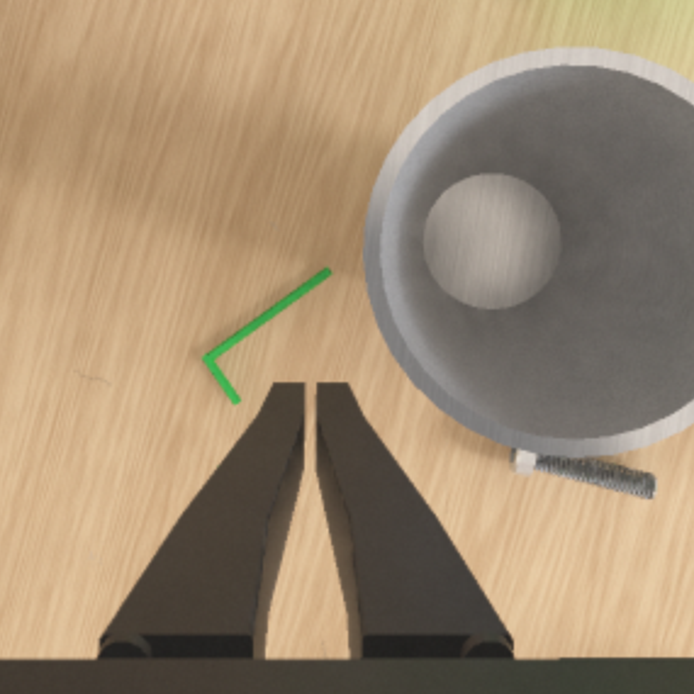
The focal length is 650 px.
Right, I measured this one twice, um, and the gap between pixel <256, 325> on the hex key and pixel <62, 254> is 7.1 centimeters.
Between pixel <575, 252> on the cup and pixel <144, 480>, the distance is 15.5 centimeters.
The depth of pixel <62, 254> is 21.5 centimeters.
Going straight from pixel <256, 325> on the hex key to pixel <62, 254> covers 7.1 centimeters.
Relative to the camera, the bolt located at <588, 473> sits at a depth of 20.4 centimeters.
